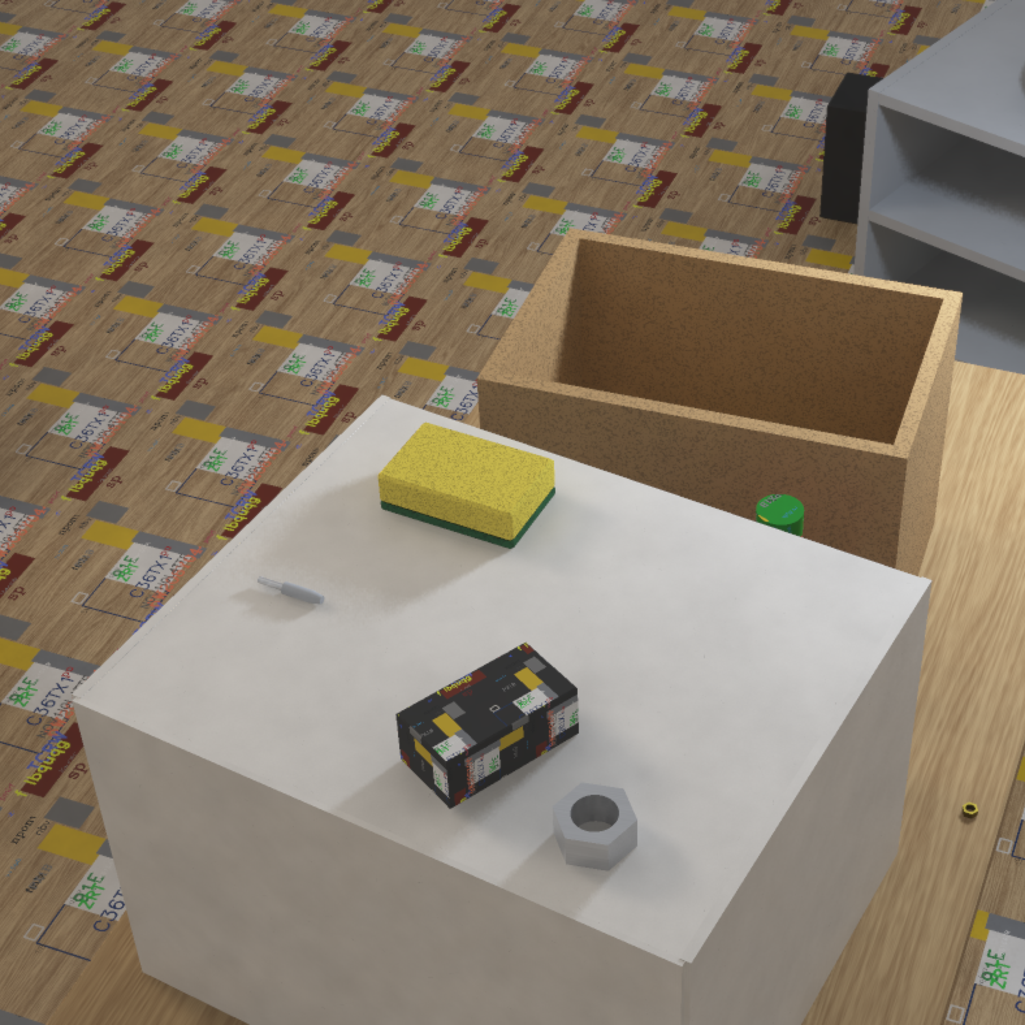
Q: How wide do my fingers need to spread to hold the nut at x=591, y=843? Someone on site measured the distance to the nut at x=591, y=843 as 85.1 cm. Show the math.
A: Depth ~ 85.1 cm, as given
Edge pixels: (553, 826), (636, 826)
Span in the image = 636 - 553 = 83 px
Focal length ~ 2020 px
True span = depth * span in the image / focal length = 85.1 * 83 / 2020 = 3.5 cm
